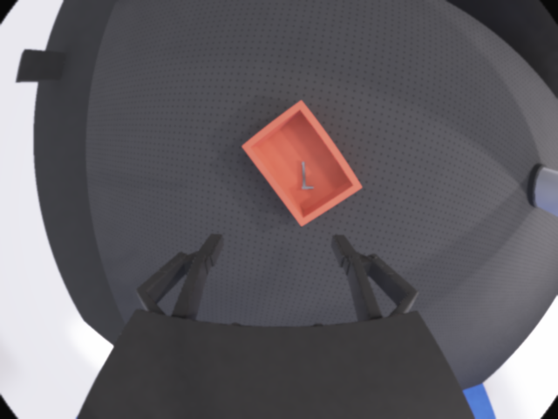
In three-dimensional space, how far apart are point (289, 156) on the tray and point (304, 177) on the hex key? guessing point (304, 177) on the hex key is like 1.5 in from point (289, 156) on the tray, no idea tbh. About 1.3 in apart.
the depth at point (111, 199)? Looks like 13.3 in.
